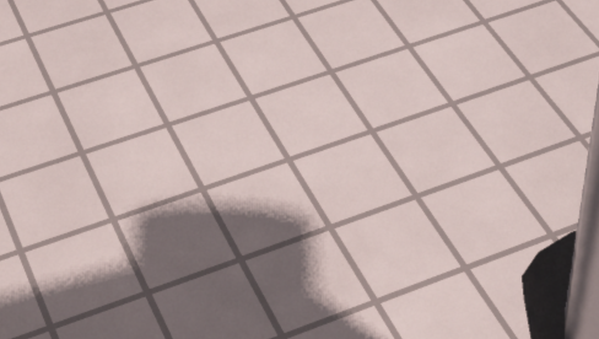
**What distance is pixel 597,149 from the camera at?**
0.34 metres

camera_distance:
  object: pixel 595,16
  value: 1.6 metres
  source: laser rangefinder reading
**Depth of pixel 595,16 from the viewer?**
1.6 metres

